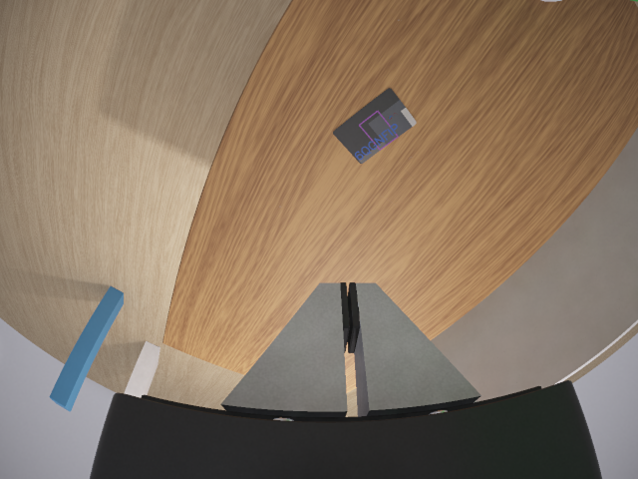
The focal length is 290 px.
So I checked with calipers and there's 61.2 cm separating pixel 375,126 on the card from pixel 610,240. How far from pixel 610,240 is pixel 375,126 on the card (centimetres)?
61.2 cm

